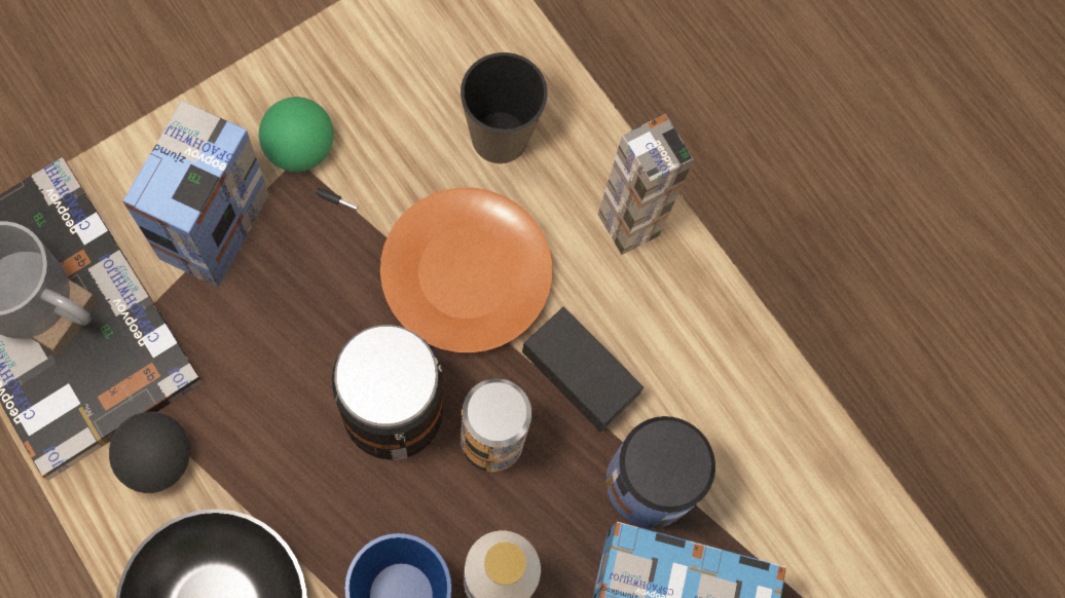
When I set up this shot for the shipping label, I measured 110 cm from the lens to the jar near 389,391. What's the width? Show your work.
Distance from the camera ≈ 110.0 cm, as given
Edges: (333, 392), (442, 392)
Apparent size = 442 − 333 = 109 px
Focal length ≈ 1510 px
True size = distance from the camera × apparent size / focal length = 110.0 × 109 / 1510 = 7.9 cm
